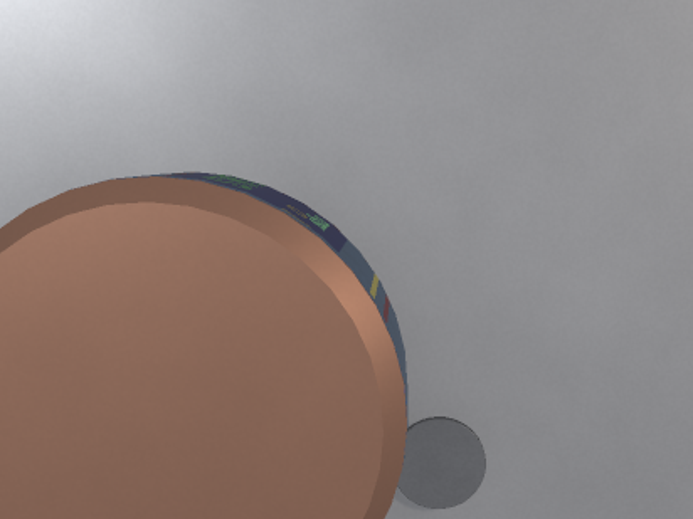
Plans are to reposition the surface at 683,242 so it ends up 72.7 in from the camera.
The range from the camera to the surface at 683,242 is 6.7 in.
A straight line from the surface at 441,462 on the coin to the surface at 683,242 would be 2.7 in long.
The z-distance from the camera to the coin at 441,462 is 7 in.
